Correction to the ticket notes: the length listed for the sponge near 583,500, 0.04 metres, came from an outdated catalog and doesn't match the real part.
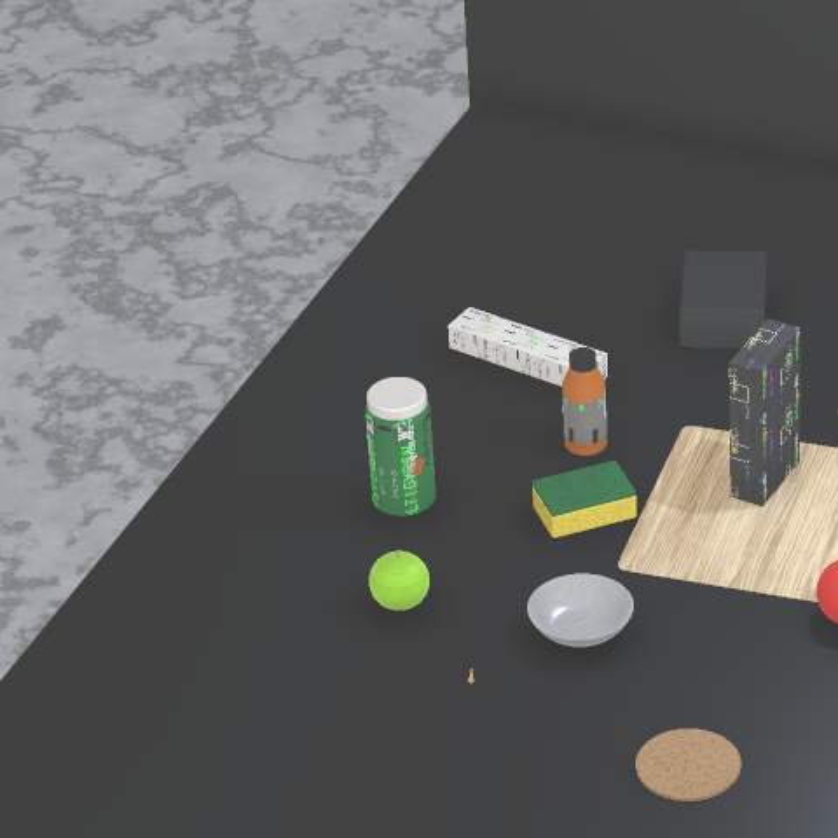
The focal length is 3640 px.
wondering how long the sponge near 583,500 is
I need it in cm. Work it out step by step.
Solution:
Depth ≈ 390.2 cm
Opposite edges: (537, 511), (633, 487)
Span in pixels = √((633 − 537)² + (511 − 487)²) = 99 px
Physical span = depth × span in pixels ÷ focal length = 390.2 × 99 ÷ 3640 = 10.6 cm
